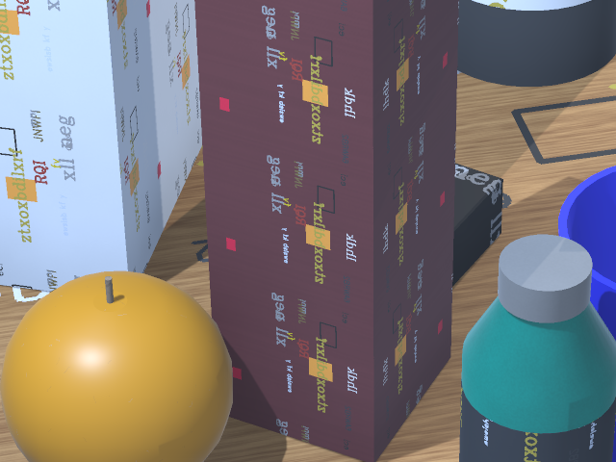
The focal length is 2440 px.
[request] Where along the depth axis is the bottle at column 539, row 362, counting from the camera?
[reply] I'd say 78.4cm.
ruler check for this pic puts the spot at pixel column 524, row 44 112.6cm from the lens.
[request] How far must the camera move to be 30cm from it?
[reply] It works out to 82.6cm.
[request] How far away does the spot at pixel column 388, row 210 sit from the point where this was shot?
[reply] 87.3cm from the camera.
